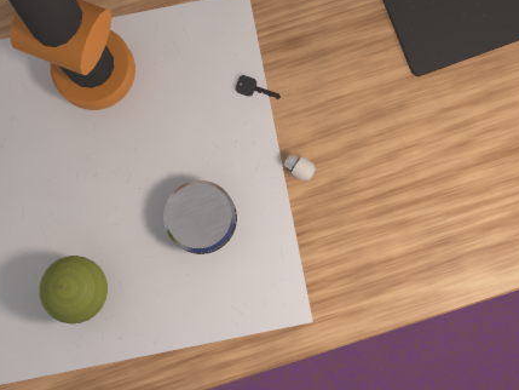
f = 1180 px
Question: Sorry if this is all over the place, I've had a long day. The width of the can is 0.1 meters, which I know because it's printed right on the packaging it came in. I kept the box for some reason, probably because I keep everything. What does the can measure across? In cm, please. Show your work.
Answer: True span = 10.0 cm (given)
There's nothing to calculate: the width is 10.0 cm.
